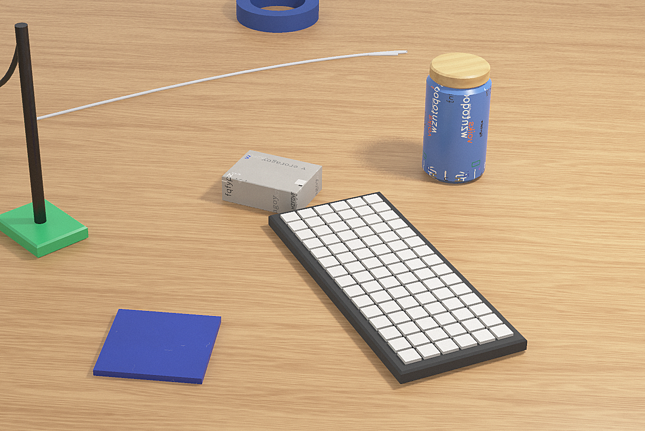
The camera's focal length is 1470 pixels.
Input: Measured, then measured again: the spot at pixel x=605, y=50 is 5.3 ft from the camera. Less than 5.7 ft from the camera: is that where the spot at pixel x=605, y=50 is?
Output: Yep.
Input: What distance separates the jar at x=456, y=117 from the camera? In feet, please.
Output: The camera is 4.3 ft from the jar at x=456, y=117.
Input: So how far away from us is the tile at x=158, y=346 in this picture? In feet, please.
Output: Depth: 3.7 ft.
